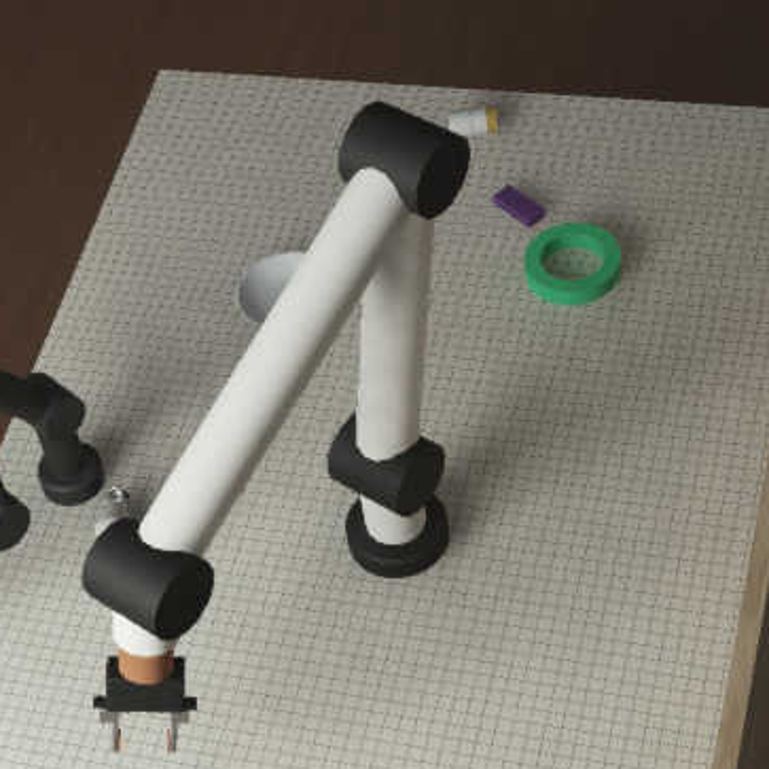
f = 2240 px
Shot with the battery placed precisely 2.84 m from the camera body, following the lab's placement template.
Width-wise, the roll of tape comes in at 0.11 m.
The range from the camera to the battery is 2.84 m.
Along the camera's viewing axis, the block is 2.75 m out.
